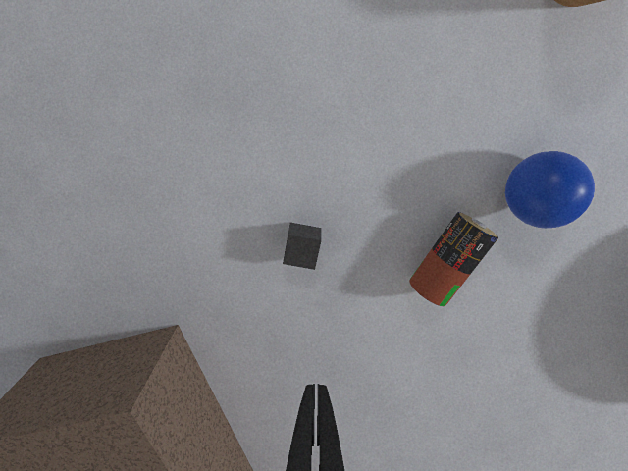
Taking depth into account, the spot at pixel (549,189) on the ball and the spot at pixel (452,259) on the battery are 58mm apart.
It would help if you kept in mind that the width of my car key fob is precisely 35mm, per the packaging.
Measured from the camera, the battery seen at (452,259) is 215mm away.
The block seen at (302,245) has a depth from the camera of 219mm.
